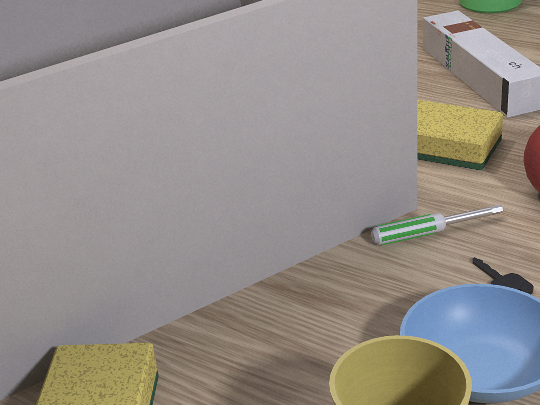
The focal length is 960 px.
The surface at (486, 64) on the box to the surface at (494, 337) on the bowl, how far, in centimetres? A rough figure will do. 38 centimeters
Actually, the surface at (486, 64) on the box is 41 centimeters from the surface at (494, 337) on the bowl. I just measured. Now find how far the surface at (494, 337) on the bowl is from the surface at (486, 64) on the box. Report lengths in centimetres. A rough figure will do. 41 centimeters
